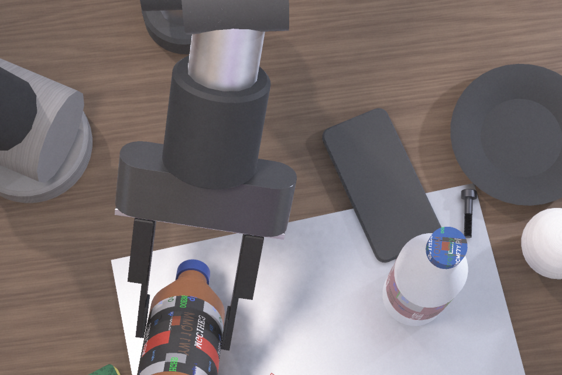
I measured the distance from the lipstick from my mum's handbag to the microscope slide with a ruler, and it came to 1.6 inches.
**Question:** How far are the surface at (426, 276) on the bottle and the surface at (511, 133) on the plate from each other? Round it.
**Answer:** Around 10 inches

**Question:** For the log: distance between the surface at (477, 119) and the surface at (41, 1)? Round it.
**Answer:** Around 18 inches

